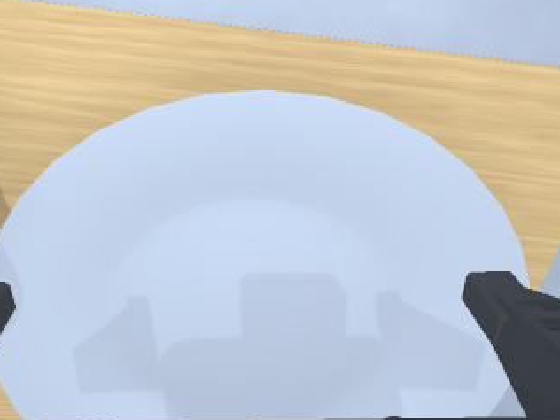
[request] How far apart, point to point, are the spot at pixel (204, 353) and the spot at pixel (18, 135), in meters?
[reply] 0.144 m
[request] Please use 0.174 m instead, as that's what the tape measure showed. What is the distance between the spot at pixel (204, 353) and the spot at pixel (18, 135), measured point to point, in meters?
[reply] 0.174 m
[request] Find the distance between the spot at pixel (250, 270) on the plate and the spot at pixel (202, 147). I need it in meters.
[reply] 0.086 m
